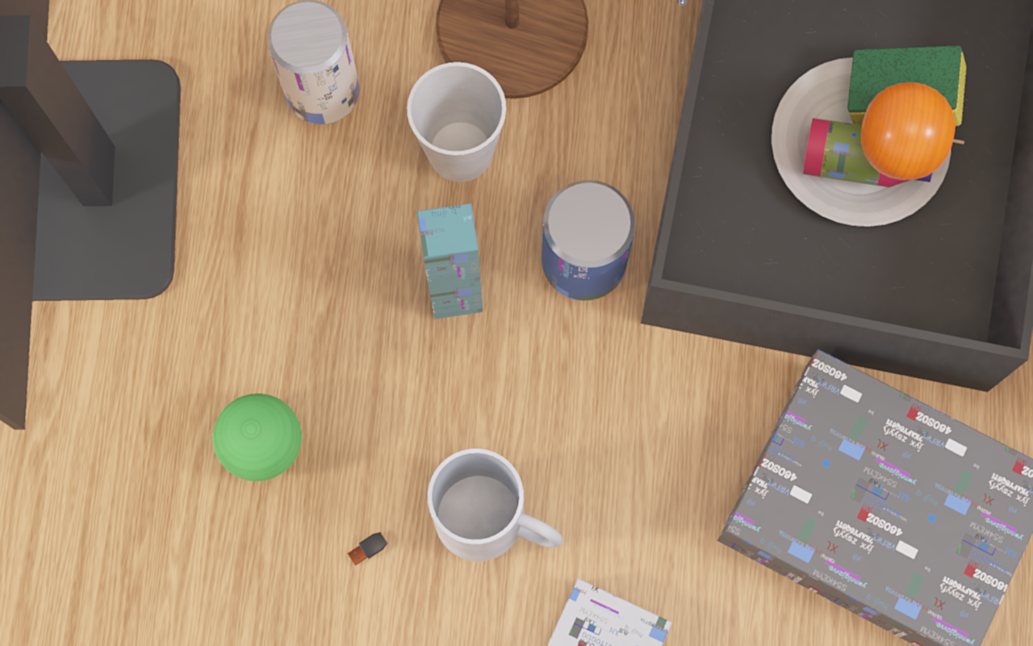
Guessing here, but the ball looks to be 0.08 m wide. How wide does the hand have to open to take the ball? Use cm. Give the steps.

Distance ≈ 139.0 cm
Opposite edges: (213, 437), (301, 437)
Size in the image = 301 − 213 = 88 px
Focal length ≈ 1710 px
Physical size = distance × size in the image ÷ focal length = 139.0 × 88 ÷ 1710 = 7.2 cm
